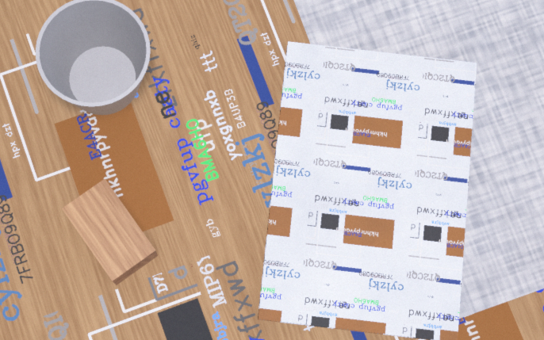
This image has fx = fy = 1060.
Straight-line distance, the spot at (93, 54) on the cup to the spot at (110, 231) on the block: 16 centimetres.
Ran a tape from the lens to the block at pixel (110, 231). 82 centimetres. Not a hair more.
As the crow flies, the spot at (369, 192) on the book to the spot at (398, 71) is 10.6 centimetres.
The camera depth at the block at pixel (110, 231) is 82 centimetres.
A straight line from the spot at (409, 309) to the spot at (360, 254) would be 5.8 centimetres long.
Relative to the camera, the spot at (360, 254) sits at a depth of 85.5 centimetres.
